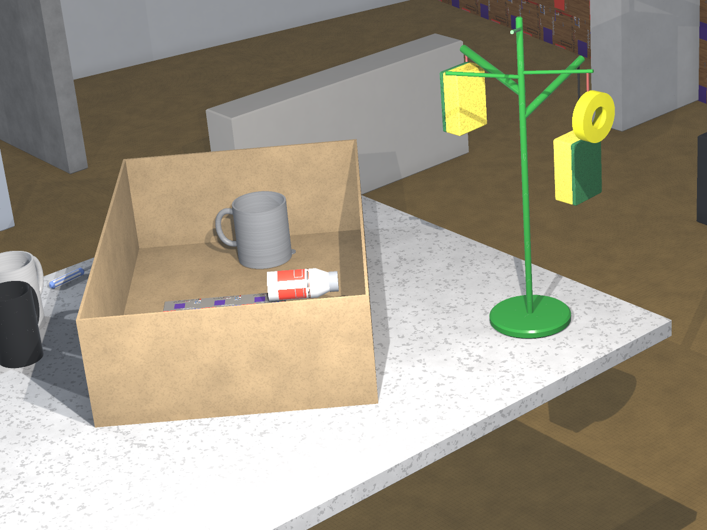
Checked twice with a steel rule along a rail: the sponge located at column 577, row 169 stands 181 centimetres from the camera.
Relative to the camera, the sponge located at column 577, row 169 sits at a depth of 181 centimetres.
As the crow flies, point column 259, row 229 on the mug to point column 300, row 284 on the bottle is 26 centimetres.
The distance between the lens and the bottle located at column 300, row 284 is 179 centimetres.
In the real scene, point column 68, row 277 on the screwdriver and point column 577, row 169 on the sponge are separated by 70 centimetres, point to point.
